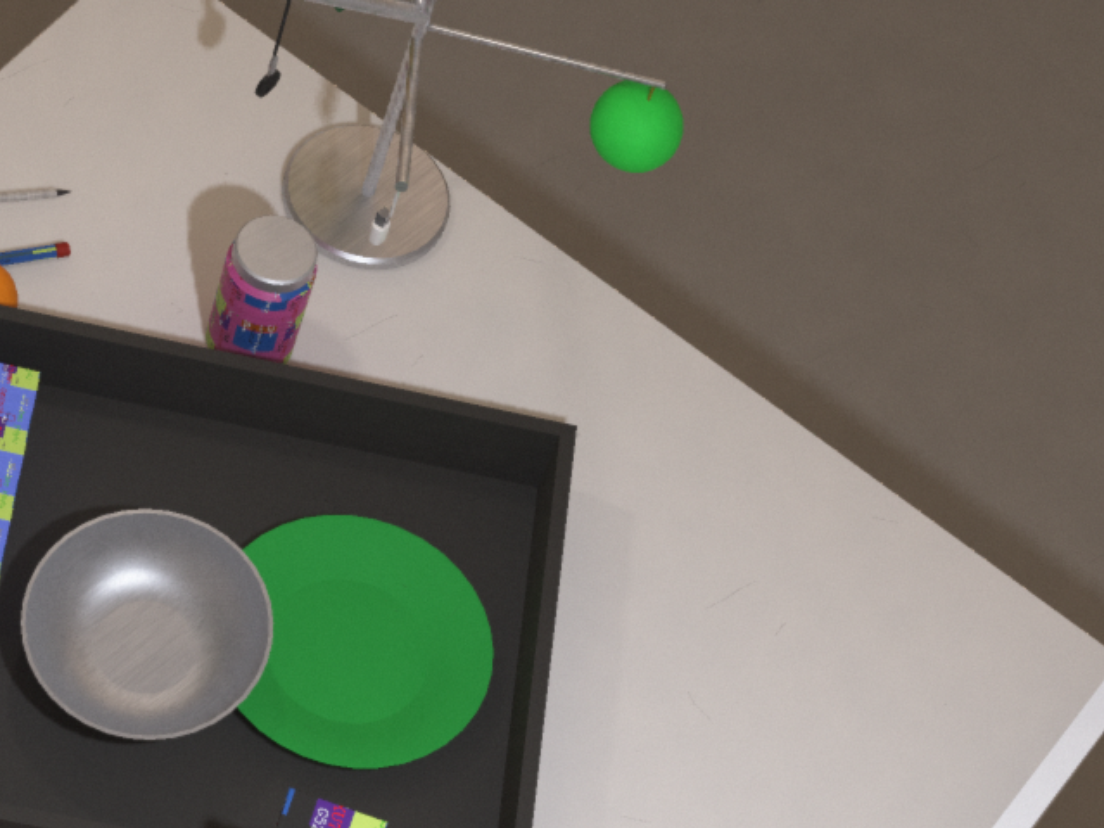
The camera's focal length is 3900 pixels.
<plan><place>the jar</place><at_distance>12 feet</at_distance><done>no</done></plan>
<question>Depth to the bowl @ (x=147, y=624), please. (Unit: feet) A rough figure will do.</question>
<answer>~9 feet</answer>
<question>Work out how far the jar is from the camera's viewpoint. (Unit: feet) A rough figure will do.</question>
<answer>~9 feet</answer>
